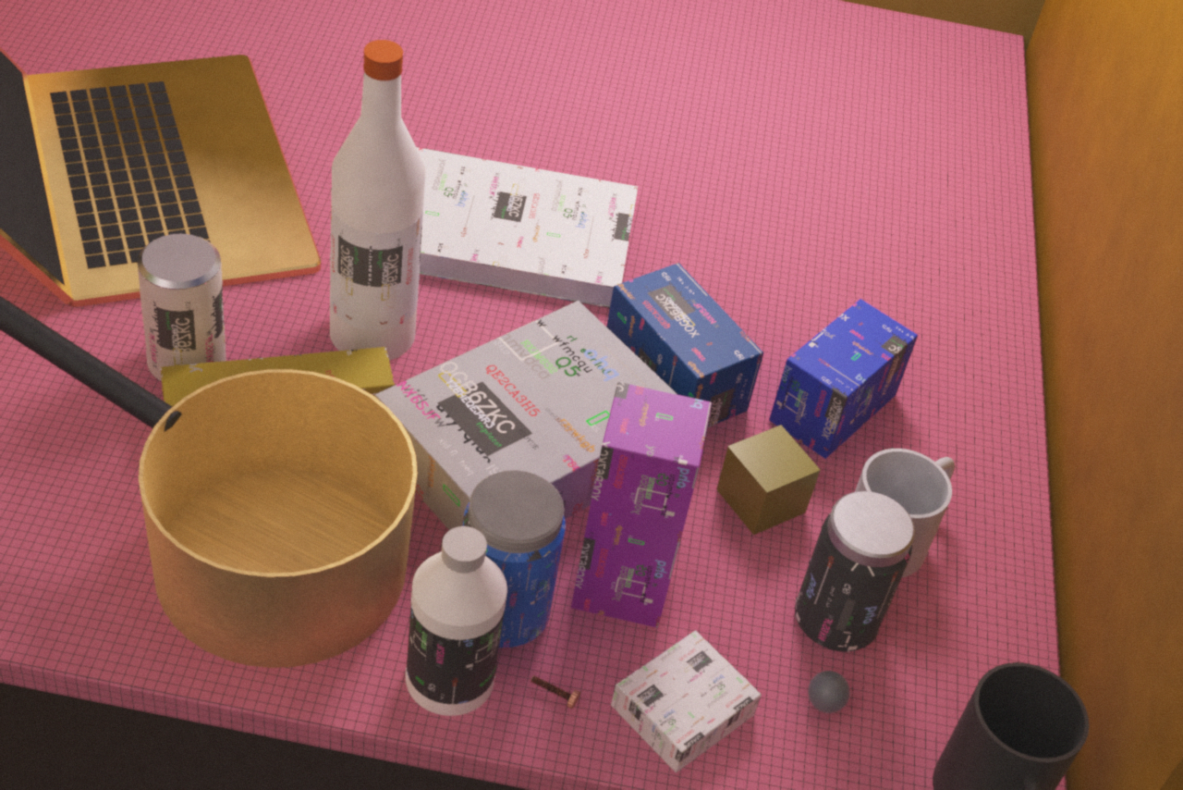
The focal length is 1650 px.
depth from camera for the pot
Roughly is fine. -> around 132 cm
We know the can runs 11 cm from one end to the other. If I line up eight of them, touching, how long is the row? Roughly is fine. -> 88 cm
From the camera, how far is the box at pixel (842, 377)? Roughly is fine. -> around 142 cm
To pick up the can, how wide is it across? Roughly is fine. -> around 6 cm
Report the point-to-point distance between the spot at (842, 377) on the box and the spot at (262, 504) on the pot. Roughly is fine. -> around 50 cm
